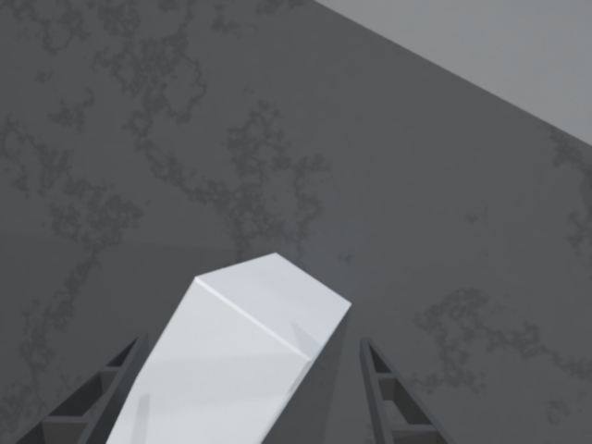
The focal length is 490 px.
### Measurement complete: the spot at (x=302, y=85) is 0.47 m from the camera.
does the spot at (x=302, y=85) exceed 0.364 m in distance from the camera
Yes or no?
yes

